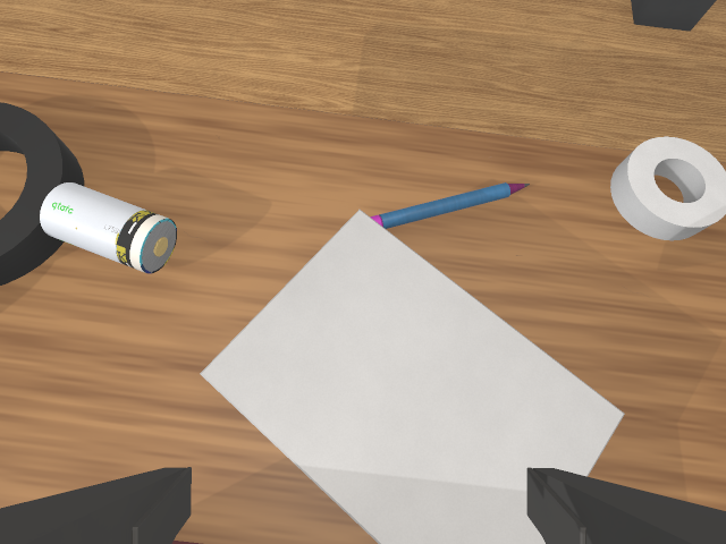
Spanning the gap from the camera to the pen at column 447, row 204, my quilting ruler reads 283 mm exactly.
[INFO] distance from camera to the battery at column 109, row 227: 242 mm
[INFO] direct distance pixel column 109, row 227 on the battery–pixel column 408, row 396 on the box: 181 mm
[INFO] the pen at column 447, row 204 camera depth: 283 mm
